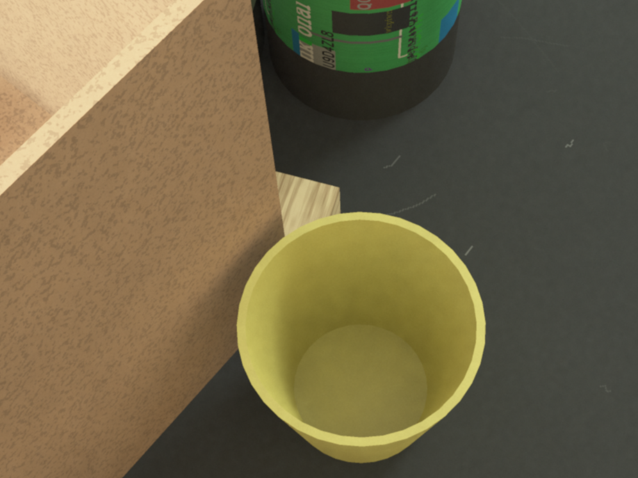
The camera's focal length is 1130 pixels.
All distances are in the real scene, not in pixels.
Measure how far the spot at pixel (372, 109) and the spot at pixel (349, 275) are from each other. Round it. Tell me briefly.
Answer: Roughly 10 centimeters in a straight line.
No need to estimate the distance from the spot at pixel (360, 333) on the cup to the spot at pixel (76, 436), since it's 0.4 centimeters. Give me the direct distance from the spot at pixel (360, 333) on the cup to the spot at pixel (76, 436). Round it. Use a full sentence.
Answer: It looks closer to 13 centimeters, so I'd double-check that 0.4 centimeters.
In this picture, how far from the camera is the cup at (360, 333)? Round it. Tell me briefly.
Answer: 47 centimeters or so.
